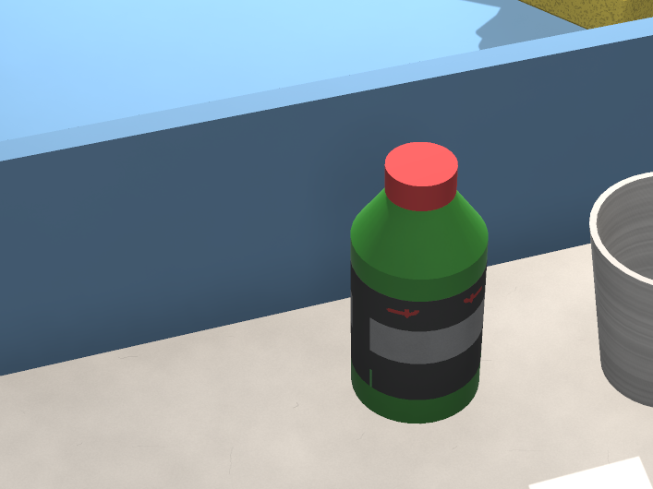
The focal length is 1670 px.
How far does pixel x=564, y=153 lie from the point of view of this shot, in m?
approximately 0.791 metres
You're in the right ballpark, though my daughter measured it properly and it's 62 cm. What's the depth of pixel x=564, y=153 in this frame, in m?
0.62 metres
